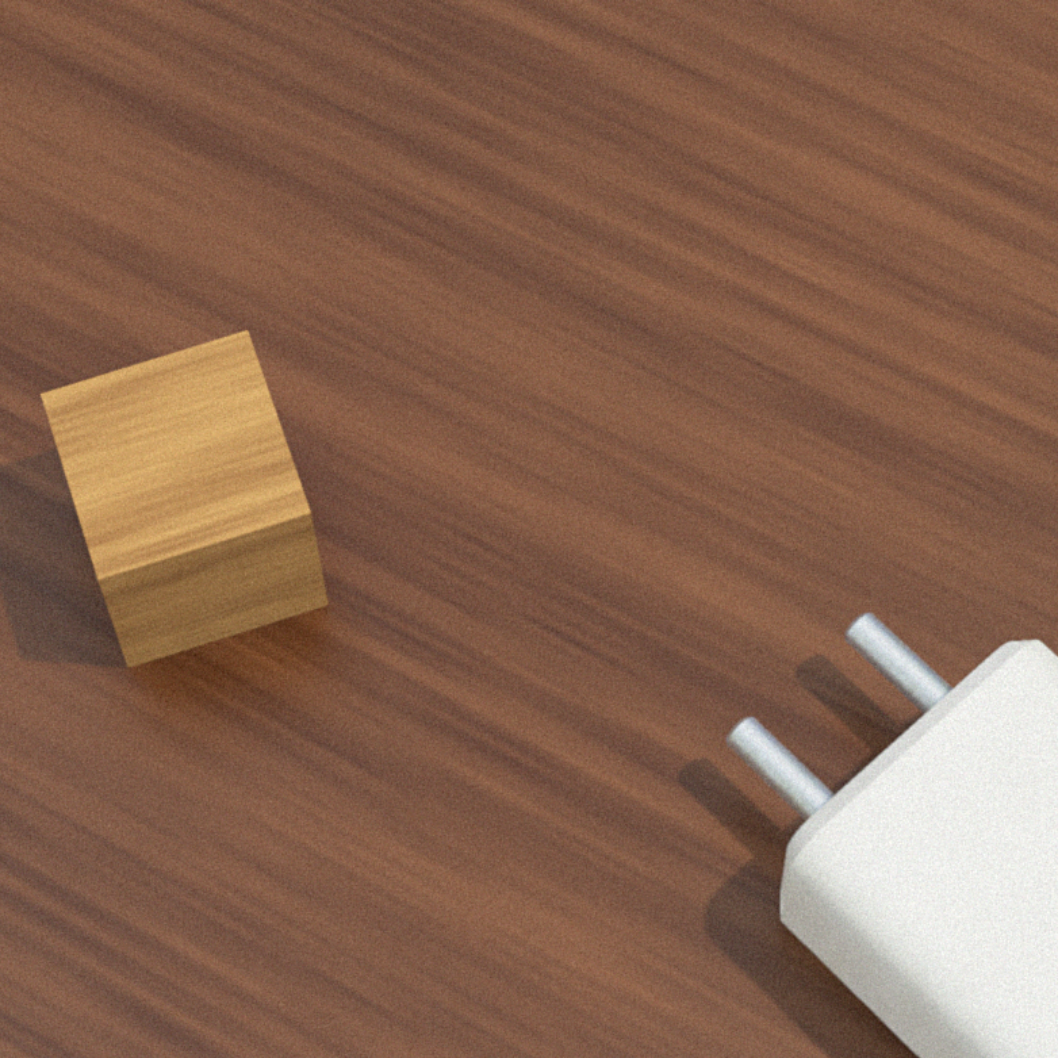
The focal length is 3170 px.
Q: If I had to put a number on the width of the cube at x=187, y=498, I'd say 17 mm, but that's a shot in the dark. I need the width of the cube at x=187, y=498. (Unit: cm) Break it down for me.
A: Depth ~ 36.5 cm
Opposite edges: (83, 531), (294, 465)
Size in pixels = sqrt((294 - 83)**2 + (531 - 465)**2) = 221 px
Real size = depth * size in pixels / focal length = 36.5 * 221 / 3170 = 2.5 cm
